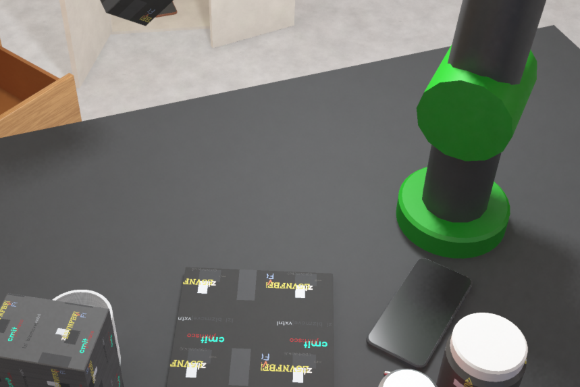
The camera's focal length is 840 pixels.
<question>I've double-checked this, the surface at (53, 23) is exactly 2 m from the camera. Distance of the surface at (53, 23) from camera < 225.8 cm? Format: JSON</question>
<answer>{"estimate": true}</answer>
